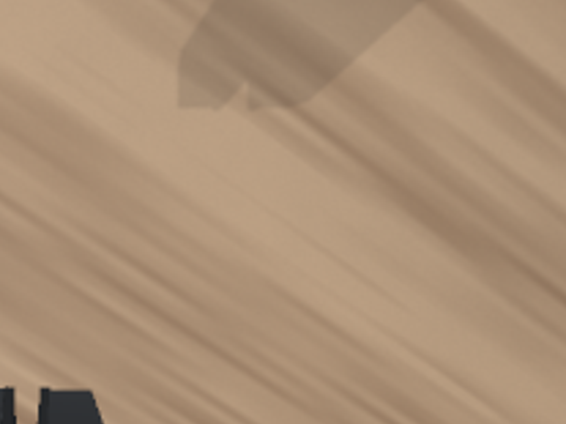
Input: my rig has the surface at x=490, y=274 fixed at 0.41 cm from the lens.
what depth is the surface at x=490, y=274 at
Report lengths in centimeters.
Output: That 0.41 cm doesn't fit this picture. I'd estimate 19.8 cm.
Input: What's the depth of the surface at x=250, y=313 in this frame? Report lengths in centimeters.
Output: 19.5 cm
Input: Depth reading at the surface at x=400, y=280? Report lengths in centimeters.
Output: 19.6 cm
